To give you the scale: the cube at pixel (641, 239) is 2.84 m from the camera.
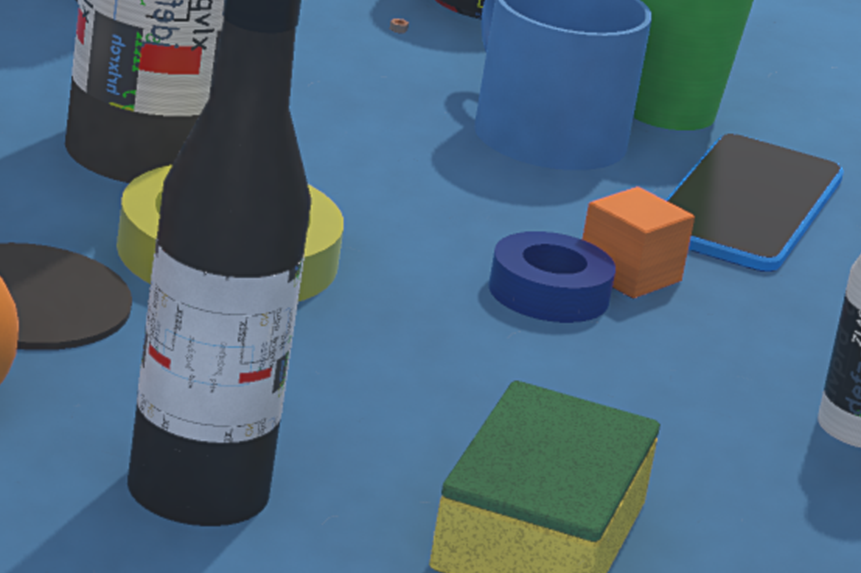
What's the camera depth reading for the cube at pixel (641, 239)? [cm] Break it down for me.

Depth = 284.0 cm (your figure)
No estimate is needed, so the answer is 284.0 cm.
